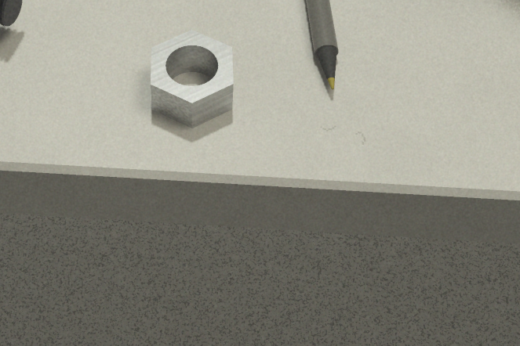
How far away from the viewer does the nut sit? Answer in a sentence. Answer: The depth at the nut is 0.332 metres.
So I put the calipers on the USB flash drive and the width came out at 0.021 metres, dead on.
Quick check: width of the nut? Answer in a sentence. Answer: In reality, the nut is 0.025 metres wide.
